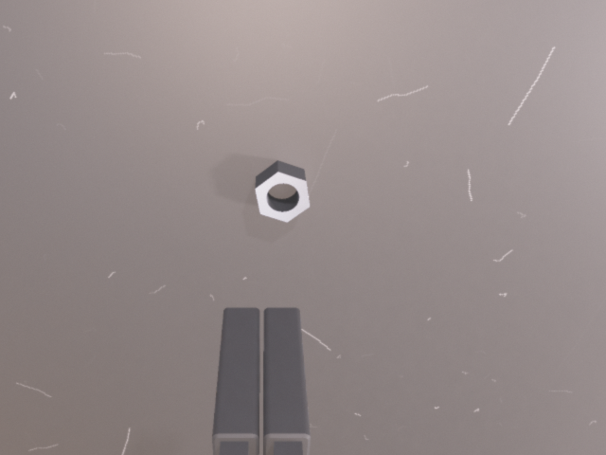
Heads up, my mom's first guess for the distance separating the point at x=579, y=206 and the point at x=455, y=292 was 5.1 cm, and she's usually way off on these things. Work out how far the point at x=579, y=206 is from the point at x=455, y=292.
6.2 cm.
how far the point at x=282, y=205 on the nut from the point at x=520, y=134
9.3 cm.
